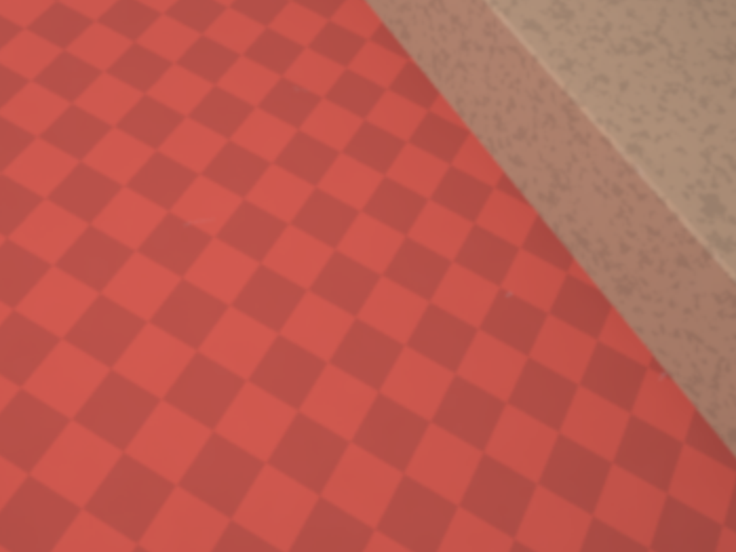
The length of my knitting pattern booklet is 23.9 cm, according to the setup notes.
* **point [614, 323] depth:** 17.8 cm
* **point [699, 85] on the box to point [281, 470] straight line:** 12.8 cm
